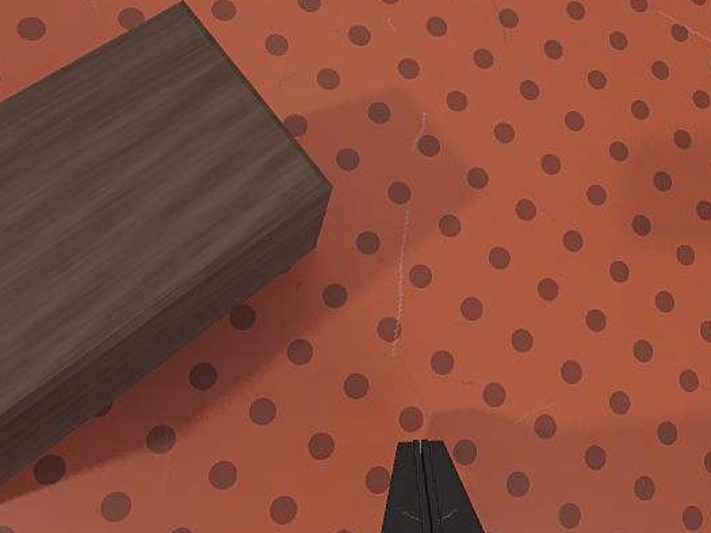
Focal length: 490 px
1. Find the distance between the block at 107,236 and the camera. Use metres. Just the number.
0.083
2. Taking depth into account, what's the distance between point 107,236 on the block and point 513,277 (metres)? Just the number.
0.12
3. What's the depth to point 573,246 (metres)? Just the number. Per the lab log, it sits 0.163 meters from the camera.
0.163
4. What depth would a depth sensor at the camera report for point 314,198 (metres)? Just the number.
0.089
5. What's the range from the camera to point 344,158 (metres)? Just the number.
0.157
